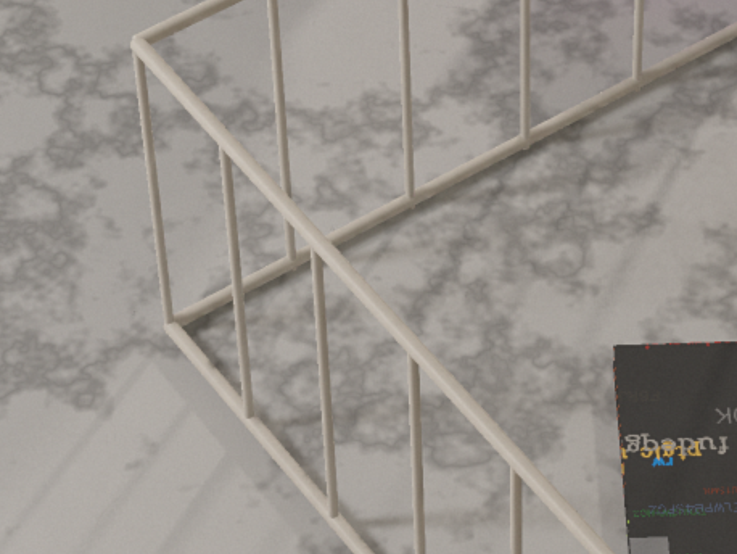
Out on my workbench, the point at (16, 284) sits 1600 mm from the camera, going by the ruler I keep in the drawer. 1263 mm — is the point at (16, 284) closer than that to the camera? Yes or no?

No.

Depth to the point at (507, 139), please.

1651 mm.

